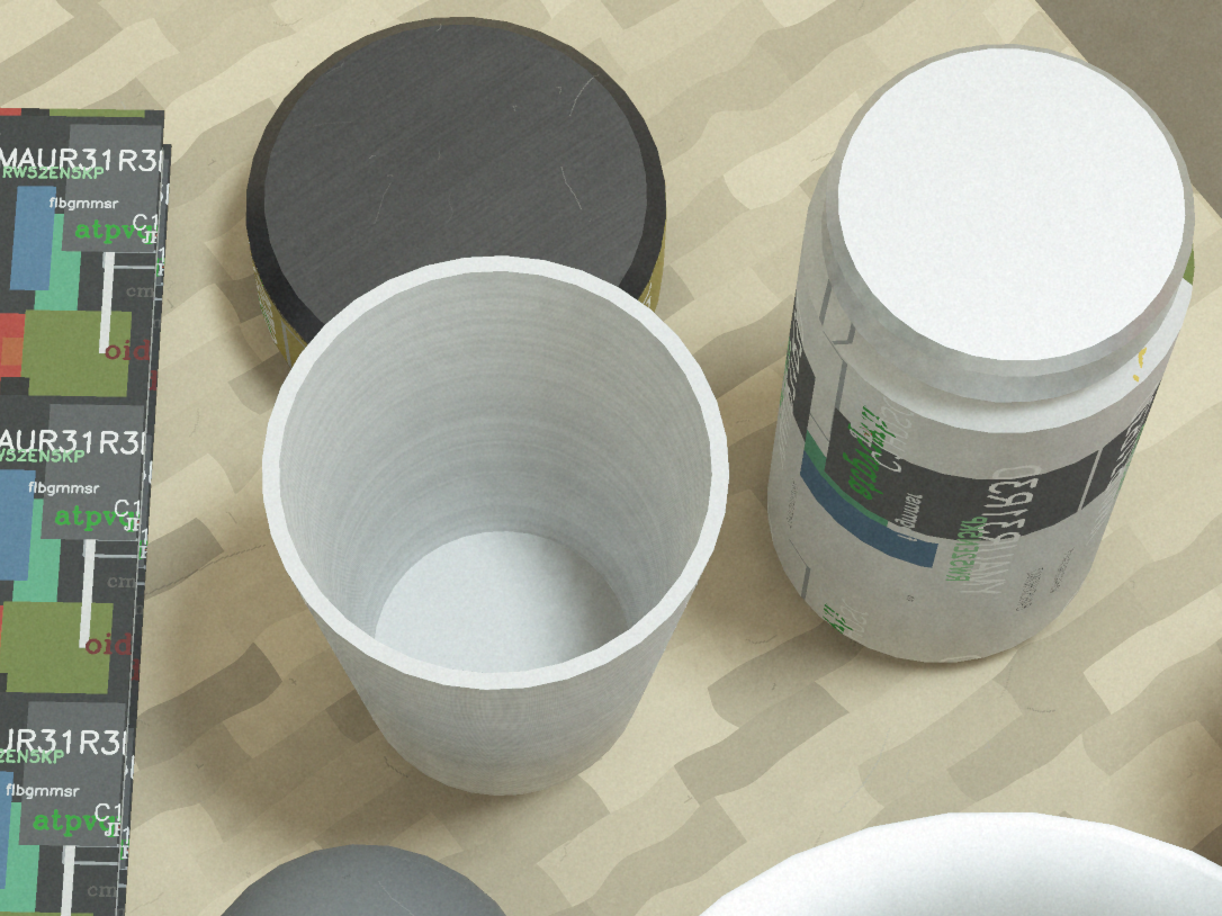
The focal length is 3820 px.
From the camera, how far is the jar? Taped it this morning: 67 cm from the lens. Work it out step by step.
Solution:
Distance ≈ 67.0 cm (given)
Answer: 67.0 cm
